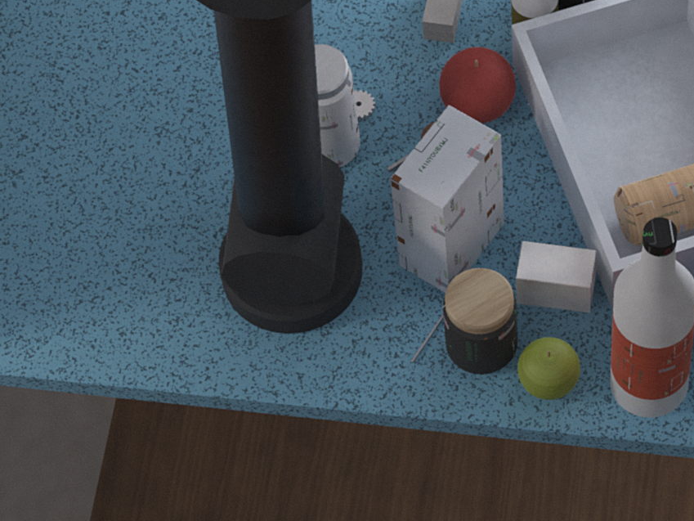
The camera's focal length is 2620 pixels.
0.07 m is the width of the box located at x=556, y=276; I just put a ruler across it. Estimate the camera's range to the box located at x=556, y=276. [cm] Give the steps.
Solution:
Real size = 7.0 cm (your figure)
Opposite edges: (517, 272), (594, 281)
Apparent size = √((594 − 517)² + (281 − 272)²) = 78 px
Distance from the camera = focal length × real size / apparent size = 2620 × 7.0 / 78 = 235.1 cm
